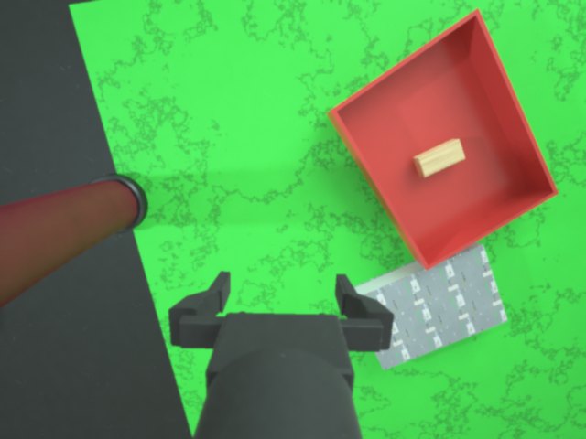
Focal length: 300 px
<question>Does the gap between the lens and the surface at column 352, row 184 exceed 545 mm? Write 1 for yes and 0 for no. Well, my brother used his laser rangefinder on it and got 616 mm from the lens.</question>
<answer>1</answer>
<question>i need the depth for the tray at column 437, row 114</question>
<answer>580 mm</answer>
